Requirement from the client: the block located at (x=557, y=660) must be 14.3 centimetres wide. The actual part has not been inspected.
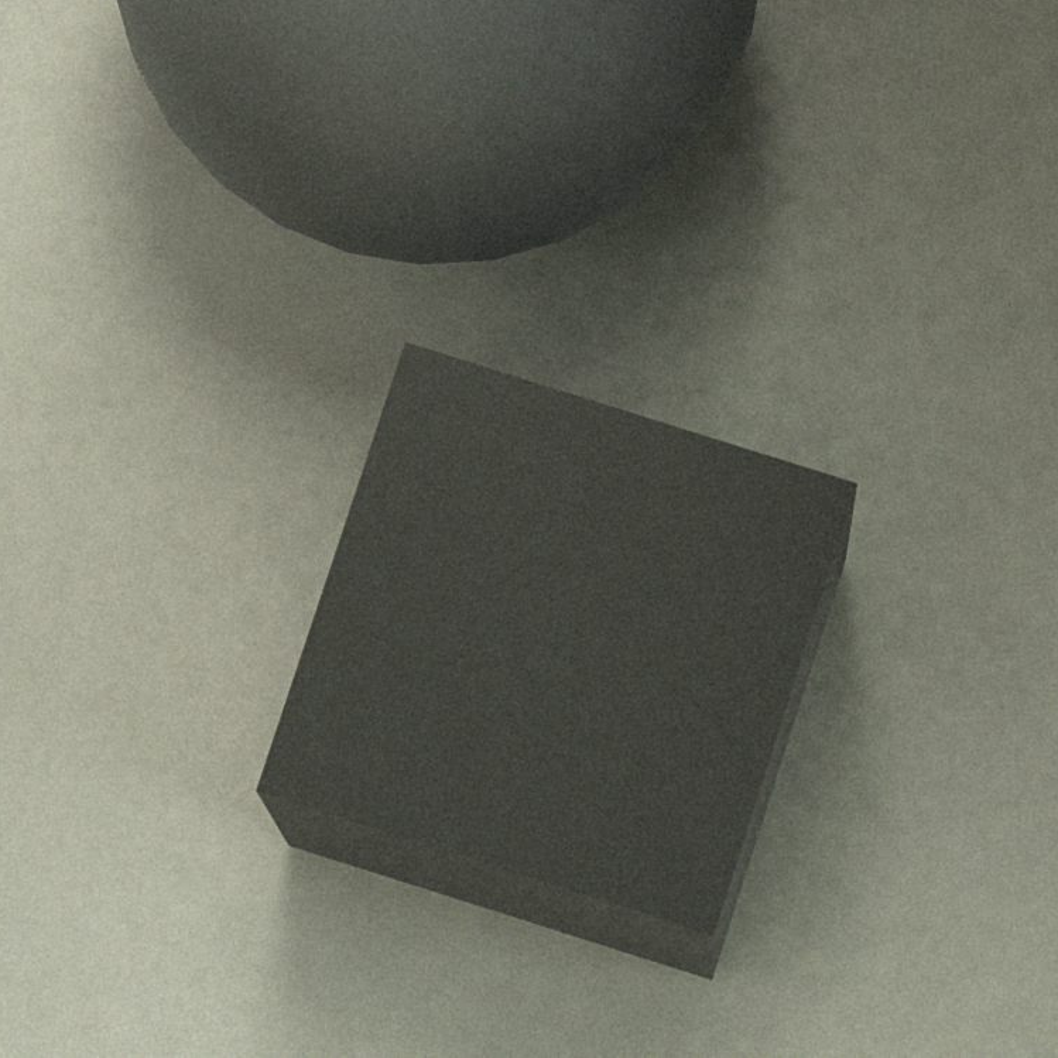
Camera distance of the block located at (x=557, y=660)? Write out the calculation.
Actual size ≈ 4.0 cm
Edge pixels: (325, 585), (790, 733)
Size in pixels = √((790 - 325)² + (733 - 585)²) = 488 px
Focal length ≈ 5860 px
Depth = focal length × actual size / size in pixels = 5860 × 4.0 / 488 = 48.0 cm
